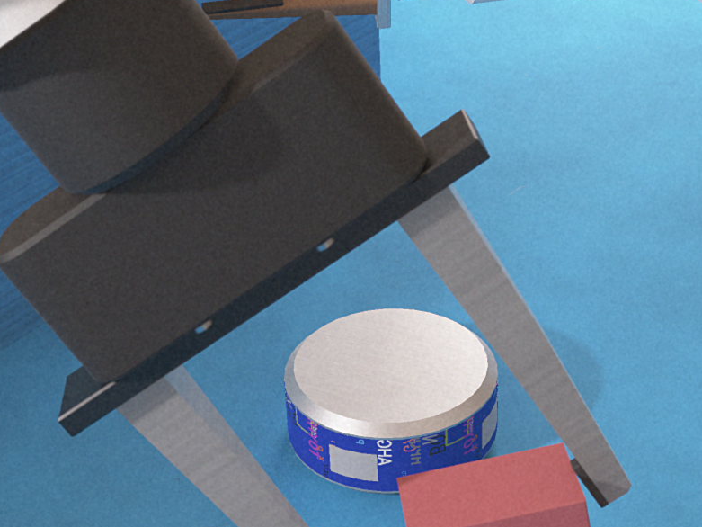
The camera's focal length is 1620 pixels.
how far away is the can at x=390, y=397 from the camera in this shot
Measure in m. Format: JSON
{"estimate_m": 0.626}

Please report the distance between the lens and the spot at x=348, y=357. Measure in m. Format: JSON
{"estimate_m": 0.649}

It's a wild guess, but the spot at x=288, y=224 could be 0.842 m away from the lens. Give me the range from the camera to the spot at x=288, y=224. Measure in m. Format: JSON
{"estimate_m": 0.361}

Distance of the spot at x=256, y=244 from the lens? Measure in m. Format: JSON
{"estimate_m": 0.362}

